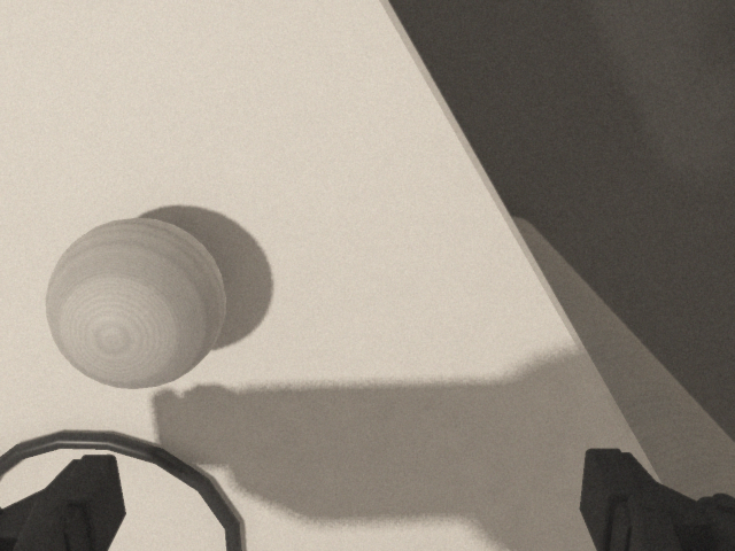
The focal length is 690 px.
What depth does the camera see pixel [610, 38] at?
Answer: 80.9 cm.
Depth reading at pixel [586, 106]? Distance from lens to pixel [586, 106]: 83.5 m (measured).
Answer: I think there's been a mix-up: it looks like 83.5 cm, not 83.5 m.
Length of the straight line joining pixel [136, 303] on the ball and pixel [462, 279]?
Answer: 9 cm.
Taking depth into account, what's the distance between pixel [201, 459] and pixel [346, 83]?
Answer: 12.2 cm.
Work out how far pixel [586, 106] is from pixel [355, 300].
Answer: 72.2 cm.
